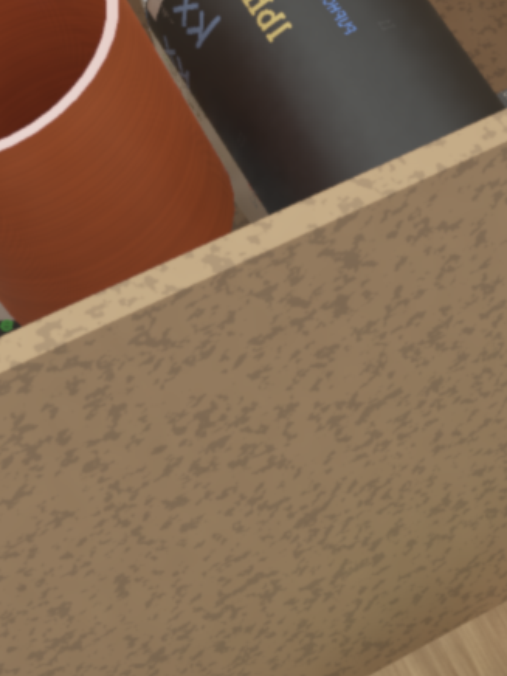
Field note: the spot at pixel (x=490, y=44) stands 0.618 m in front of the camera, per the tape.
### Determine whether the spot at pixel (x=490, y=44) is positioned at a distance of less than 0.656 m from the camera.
yes

